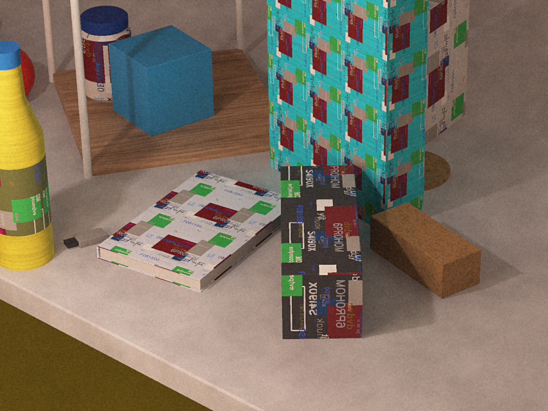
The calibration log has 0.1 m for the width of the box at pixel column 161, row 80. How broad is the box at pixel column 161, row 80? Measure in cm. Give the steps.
Physical size ≈ 10.0 cm (as stated)
So the width is 10.0 cm.
